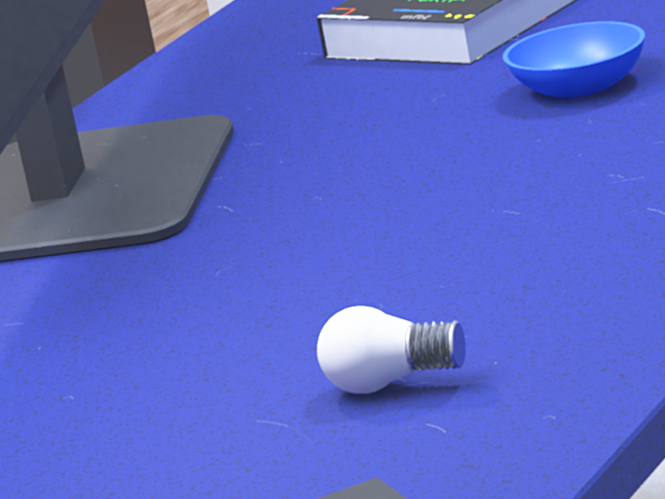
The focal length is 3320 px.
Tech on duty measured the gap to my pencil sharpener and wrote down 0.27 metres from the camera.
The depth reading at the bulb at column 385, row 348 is 1.76 metres.
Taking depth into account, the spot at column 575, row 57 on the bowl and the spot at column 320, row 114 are 0.18 metres apart.
